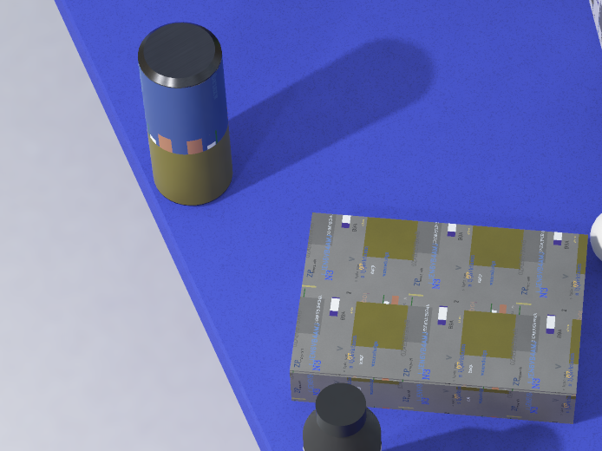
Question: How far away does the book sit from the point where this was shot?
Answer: ~171 cm

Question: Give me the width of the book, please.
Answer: ~18 cm

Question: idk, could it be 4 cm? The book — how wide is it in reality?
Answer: ~18 cm

